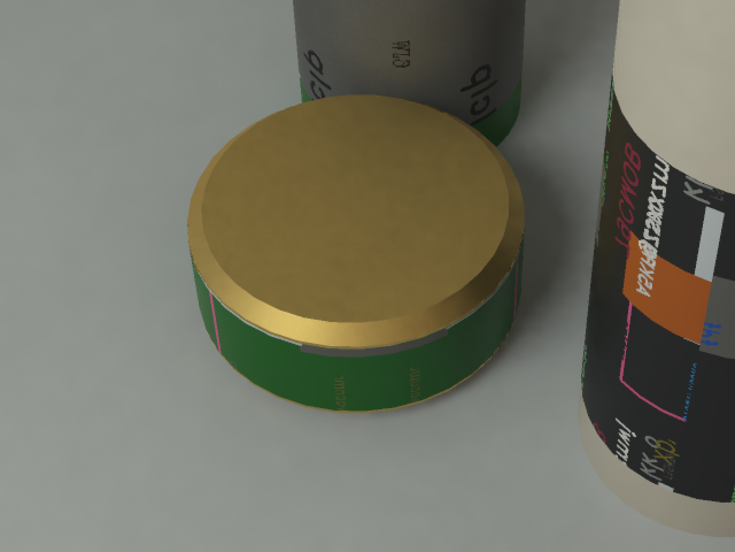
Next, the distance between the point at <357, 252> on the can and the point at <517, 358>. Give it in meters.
0.053 meters
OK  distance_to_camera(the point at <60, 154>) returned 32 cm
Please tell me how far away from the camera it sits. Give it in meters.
0.32 meters
